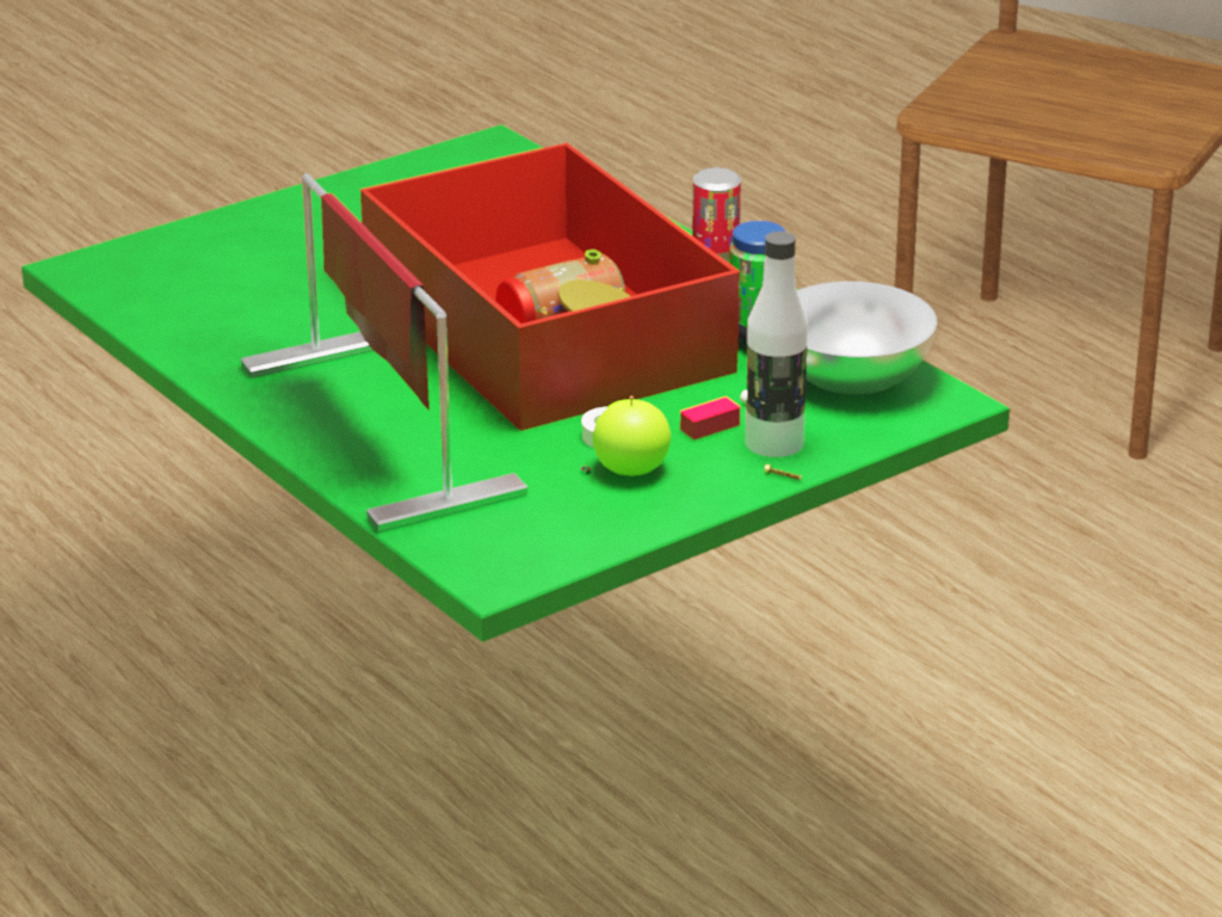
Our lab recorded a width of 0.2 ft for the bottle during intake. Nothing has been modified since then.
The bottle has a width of 0.2 ft.
